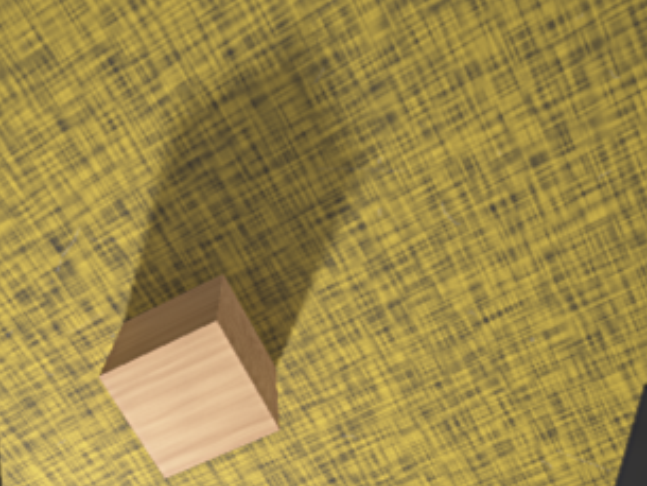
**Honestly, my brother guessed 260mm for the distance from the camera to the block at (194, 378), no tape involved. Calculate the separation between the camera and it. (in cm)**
22.1 cm

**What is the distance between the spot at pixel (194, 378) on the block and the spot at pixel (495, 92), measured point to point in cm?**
14 cm

